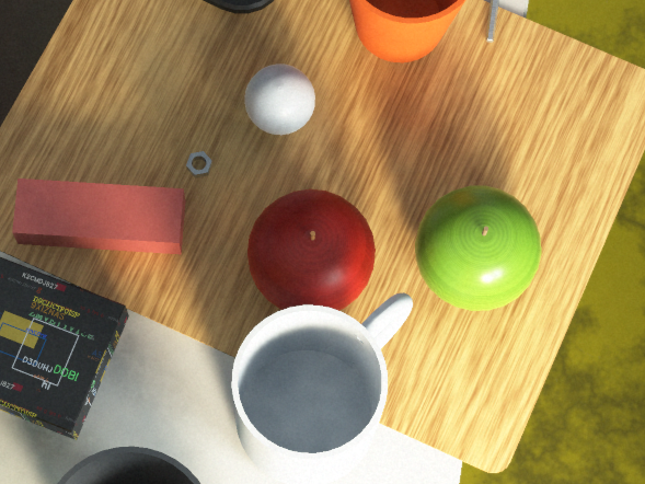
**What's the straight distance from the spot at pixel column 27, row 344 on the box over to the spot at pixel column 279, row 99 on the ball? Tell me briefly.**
7.6 inches or so.

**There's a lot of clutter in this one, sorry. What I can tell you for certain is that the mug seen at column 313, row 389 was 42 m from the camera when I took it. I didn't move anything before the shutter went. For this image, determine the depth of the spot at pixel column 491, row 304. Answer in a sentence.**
It's roughly 41.2 inches from the lens.

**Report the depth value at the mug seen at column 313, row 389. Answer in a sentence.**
About 42 inches, going by the photo. Is 42 m a typo?

